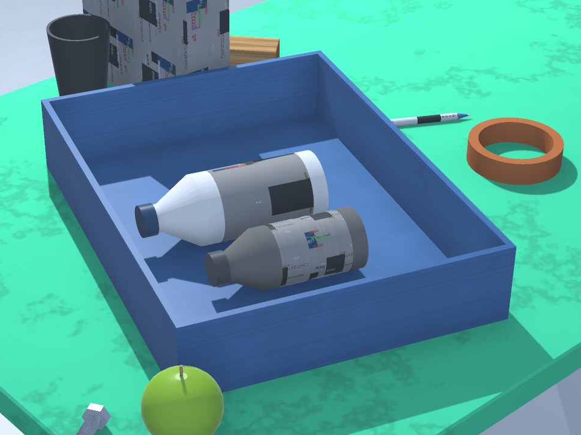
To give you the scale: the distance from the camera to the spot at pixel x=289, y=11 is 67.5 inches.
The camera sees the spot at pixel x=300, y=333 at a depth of 44 inches.
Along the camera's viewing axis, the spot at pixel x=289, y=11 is 67.5 inches out.
